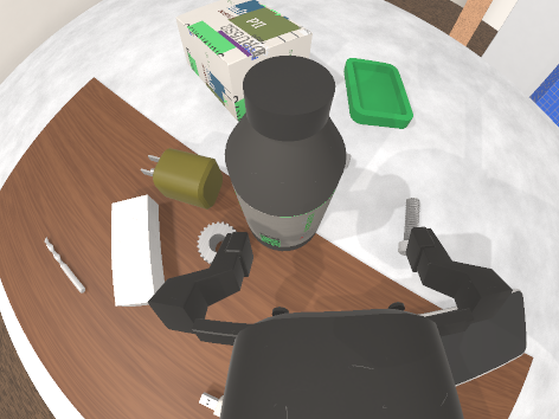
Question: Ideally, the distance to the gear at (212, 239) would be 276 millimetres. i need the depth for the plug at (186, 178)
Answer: 165 millimetres, roughly.

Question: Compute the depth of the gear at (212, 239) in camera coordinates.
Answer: Maybe 174 millimetres.

